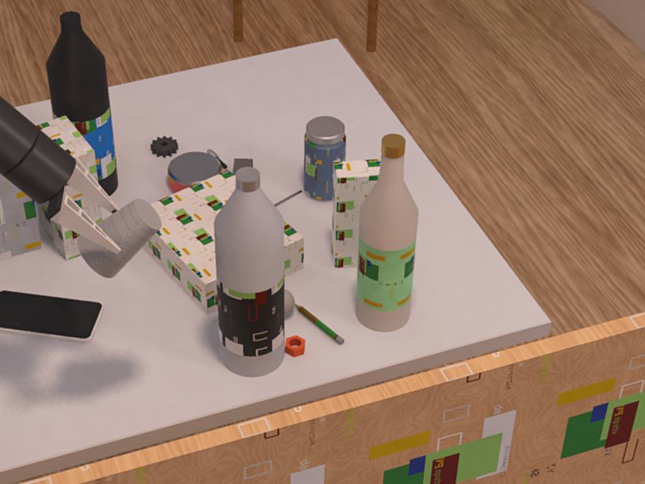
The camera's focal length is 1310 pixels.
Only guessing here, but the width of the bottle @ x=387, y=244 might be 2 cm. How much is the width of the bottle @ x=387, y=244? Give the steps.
Distance ~ 170.5 cm
Edge pixels: (359, 231), (416, 234)
Apparent size = sqrt((416 - 359)**2 + (234 - 231)**2) = 57 px
True size = distance * apparent size / focal length = 170.5 * 57 / 1310 = 7.4 cm
